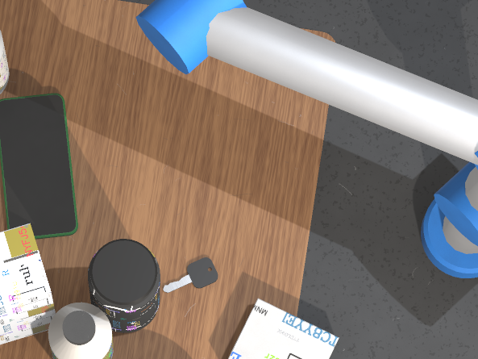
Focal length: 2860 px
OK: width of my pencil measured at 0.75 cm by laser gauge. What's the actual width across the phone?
7 cm
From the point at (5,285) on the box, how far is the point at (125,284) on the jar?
12 cm
